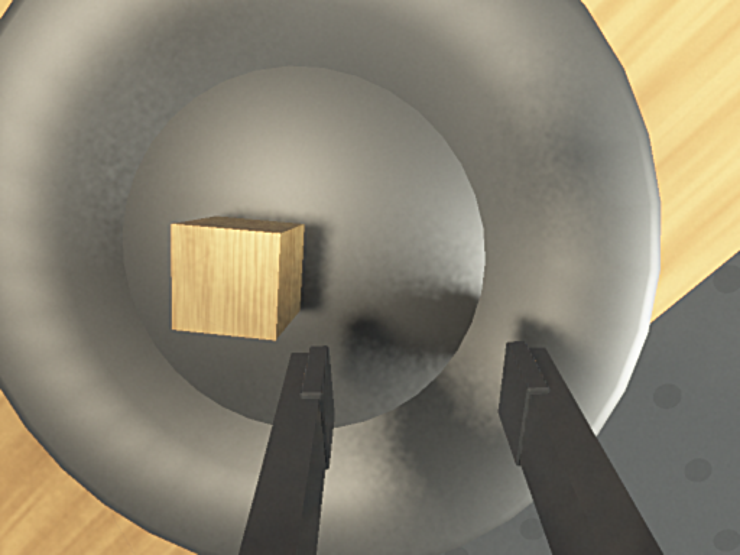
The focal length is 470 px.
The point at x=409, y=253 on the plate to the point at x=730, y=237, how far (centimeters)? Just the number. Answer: 10
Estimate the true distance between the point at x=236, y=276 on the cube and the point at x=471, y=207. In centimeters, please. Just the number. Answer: 7.4
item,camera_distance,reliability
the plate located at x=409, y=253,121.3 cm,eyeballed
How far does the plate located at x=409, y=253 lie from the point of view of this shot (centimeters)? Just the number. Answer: 15
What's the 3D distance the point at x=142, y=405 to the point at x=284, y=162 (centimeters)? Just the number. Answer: 9.7
